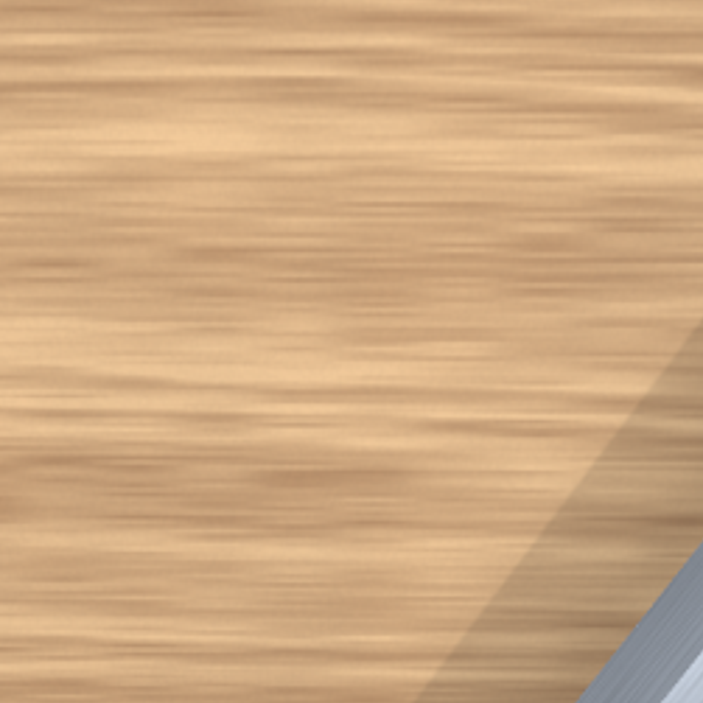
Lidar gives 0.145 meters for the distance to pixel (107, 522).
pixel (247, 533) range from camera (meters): 0.147
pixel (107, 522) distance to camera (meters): 0.145
